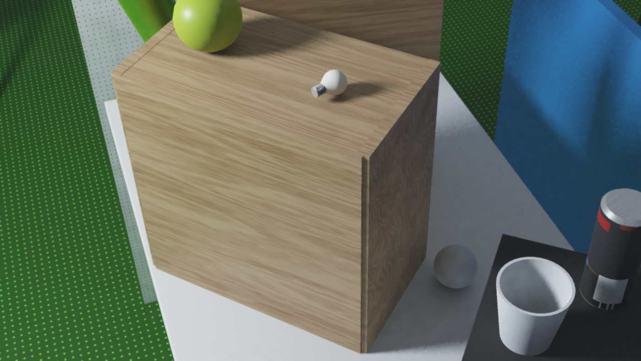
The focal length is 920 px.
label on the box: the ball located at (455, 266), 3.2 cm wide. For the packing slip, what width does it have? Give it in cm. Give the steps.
Real size = 3.2 cm (as stated)
No estimate is needed, so the answer is 3.2 cm.
